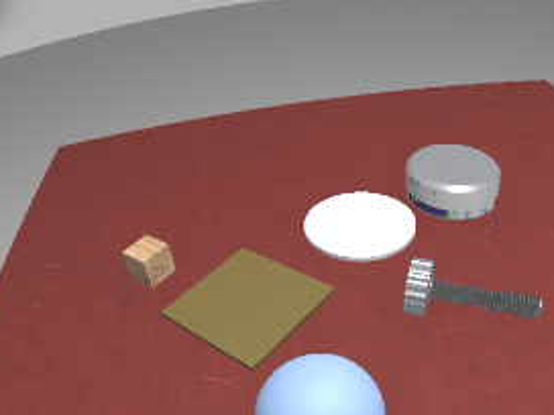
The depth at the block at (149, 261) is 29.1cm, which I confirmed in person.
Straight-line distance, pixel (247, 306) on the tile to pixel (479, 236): 14.8cm.
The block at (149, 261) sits 29.1cm from the camera.
